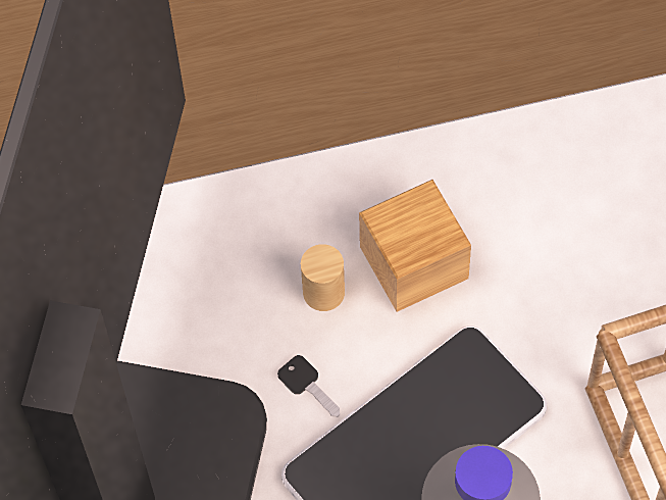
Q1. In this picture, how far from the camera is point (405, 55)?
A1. Roughly 2.465 meters.

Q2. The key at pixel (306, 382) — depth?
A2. Looks like 1.321 meters.

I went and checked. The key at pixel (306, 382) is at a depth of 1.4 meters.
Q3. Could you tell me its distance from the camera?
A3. 1.4 meters from the camera.

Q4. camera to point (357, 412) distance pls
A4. 1.384 meters.

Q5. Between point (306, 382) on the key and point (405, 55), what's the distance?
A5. It comes to 1.257 meters.

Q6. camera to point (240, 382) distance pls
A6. It's 1.405 meters away.

